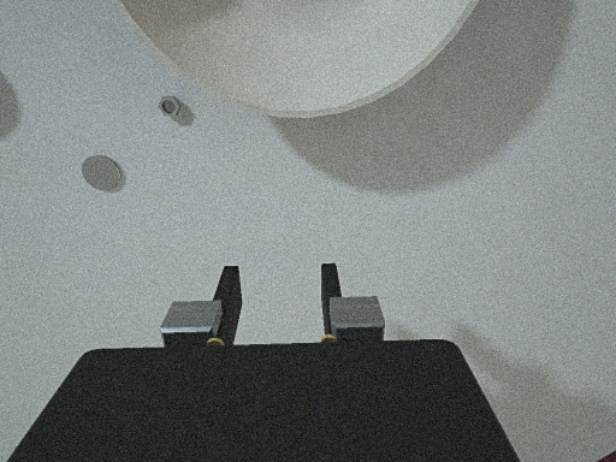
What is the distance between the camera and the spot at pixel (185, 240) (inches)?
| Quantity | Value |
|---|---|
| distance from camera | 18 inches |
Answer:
18
